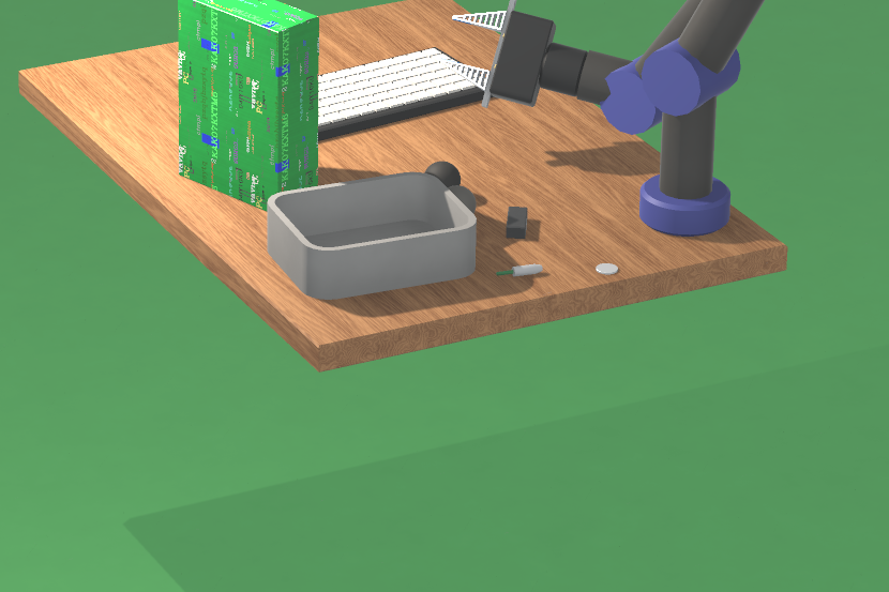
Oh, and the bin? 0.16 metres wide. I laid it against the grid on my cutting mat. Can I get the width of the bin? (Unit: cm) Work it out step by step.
Real size = 16.0 cm (from the question)
So the width is 16.0 cm.
